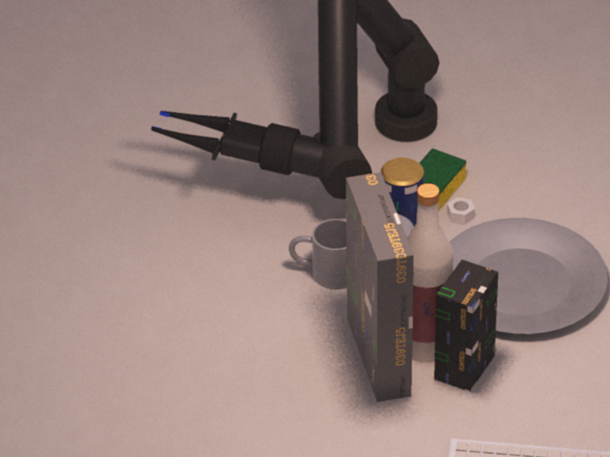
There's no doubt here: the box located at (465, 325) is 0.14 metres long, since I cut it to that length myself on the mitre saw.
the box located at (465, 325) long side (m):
0.14
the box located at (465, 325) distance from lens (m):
2.79
